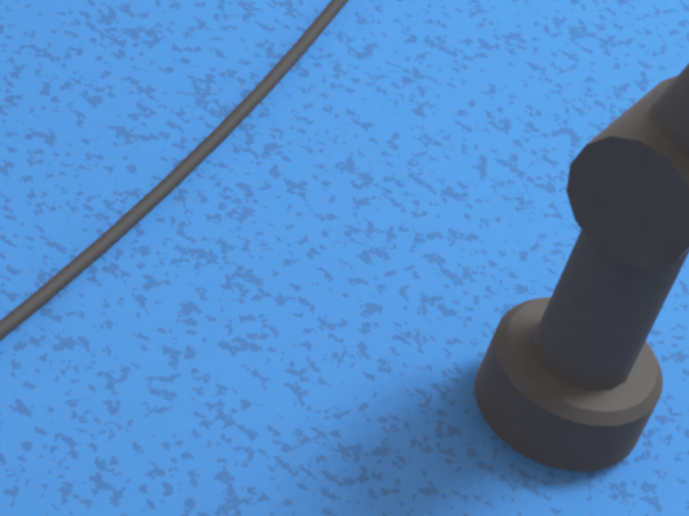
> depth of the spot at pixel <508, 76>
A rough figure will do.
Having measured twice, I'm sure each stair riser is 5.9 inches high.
~47 inches
